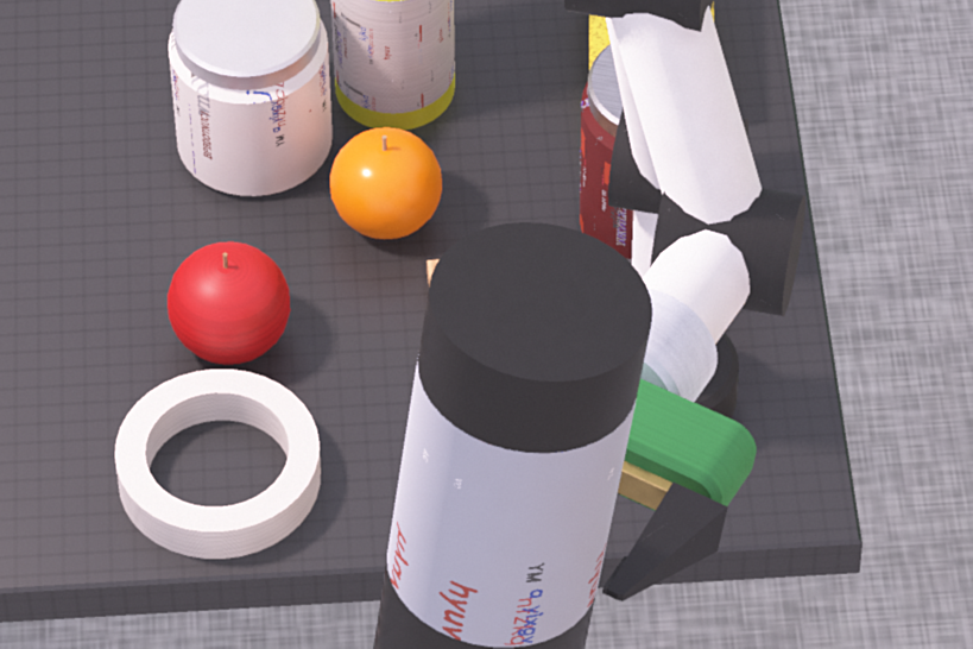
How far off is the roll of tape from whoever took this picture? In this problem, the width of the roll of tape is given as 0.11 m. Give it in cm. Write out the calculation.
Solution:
Real span = 11.0 cm (your figure)
Opposite edges: (117, 464), (320, 464)
Apparent span = 320 - 117 = 203 px
Focal length ~ 4350 px
Depth = focal length * real span / apparent span = 4350 * 11.0 / 203 = 235.7 cm
